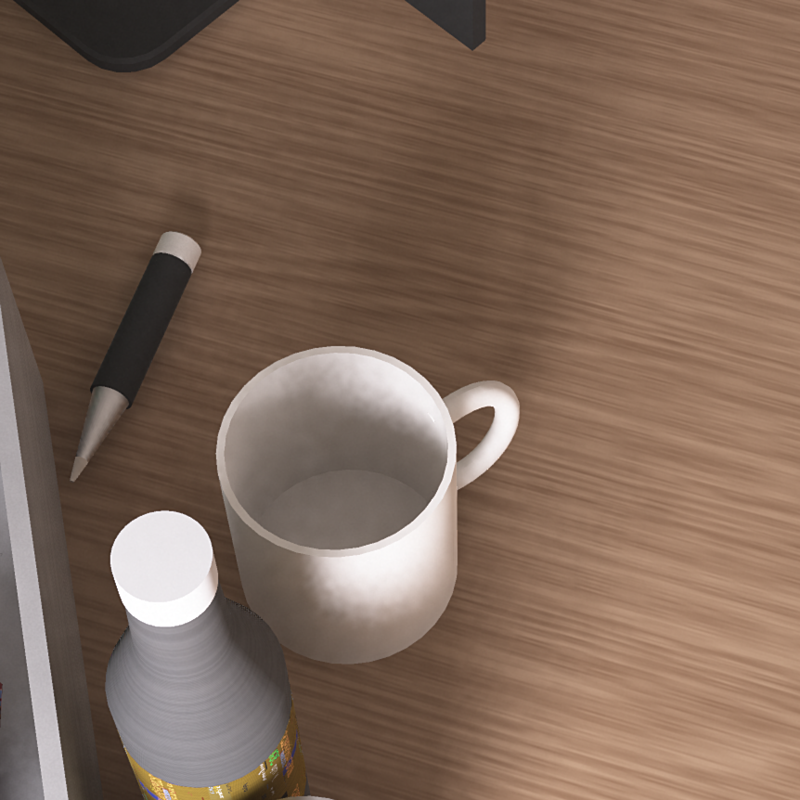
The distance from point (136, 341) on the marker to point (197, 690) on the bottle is 273 mm.
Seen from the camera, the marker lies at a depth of 932 mm.
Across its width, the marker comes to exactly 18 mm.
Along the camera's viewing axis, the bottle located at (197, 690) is 701 mm out.
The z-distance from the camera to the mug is 924 mm.
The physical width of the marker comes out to 18 mm.
